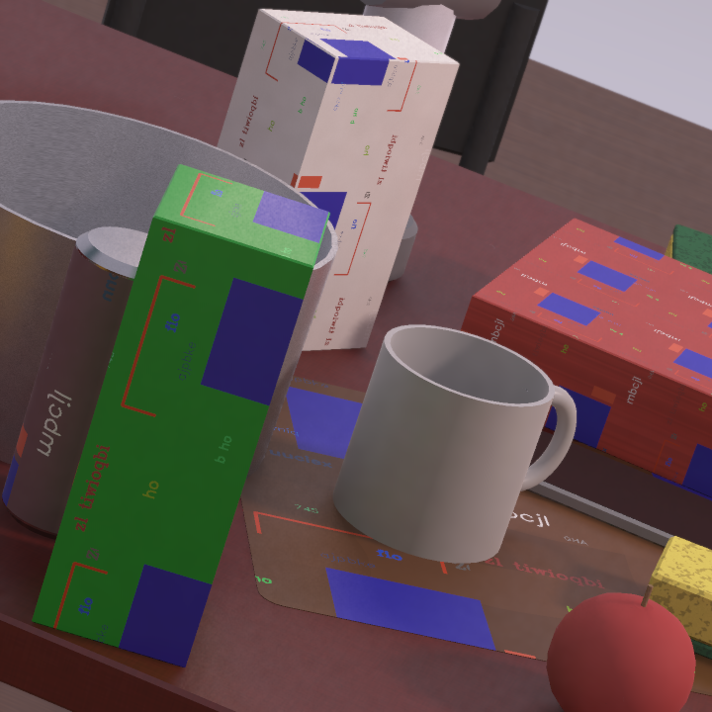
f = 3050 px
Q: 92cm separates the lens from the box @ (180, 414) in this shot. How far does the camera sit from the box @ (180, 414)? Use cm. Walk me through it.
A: Depth ≈ 92.0 cm (given)
No estimate is needed, so the answer is 92.0 cm.
